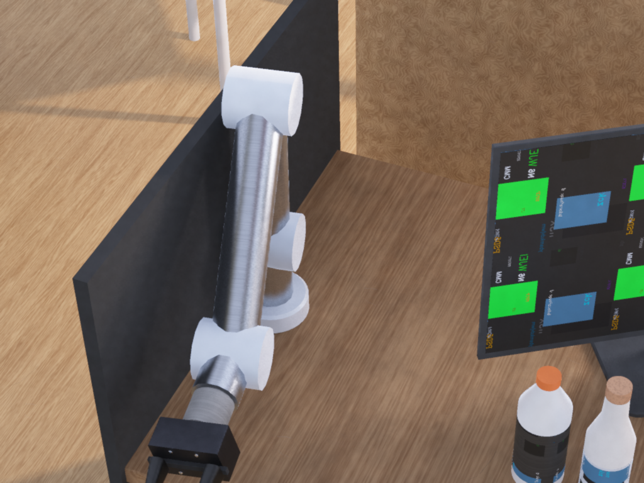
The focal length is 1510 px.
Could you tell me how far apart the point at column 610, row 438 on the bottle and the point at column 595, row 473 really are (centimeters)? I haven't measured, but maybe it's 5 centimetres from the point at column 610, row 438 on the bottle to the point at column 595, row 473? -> 6 centimetres
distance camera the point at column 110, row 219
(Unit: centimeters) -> 343 centimetres
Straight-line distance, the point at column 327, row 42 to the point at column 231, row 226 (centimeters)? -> 48 centimetres
